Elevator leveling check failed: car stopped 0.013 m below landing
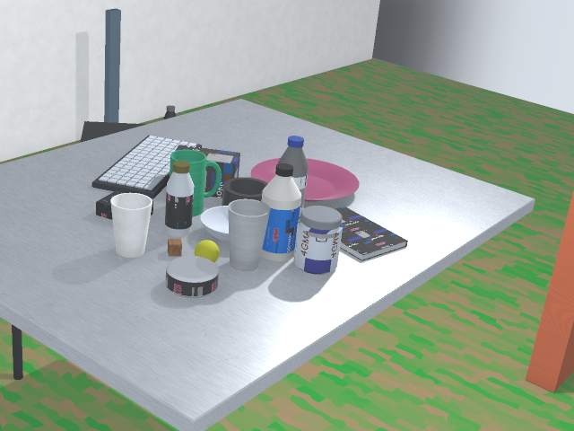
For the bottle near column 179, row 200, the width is 0.05 m.
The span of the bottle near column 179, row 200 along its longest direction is 0.14 m.
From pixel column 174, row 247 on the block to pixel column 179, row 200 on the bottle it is 0.09 m.
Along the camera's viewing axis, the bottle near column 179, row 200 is 1.56 m out.
